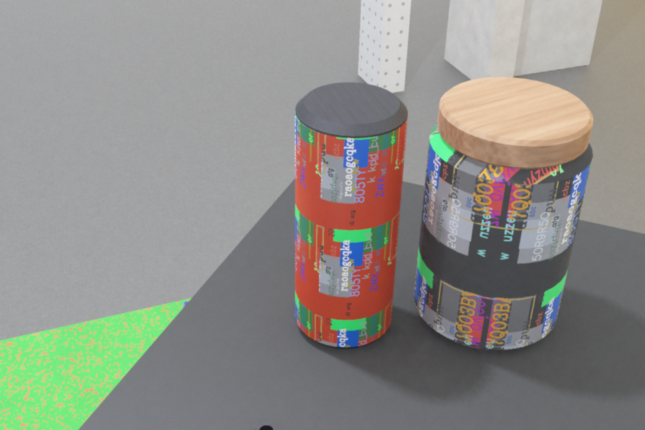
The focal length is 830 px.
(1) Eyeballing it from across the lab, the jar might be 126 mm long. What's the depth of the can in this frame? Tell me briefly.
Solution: Around 392 mm.
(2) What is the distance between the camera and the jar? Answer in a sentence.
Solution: I'd estimate 391 mm.
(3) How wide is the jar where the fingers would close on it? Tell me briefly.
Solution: 77 mm, roughly.
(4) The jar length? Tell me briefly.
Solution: Roughly 142 mm.
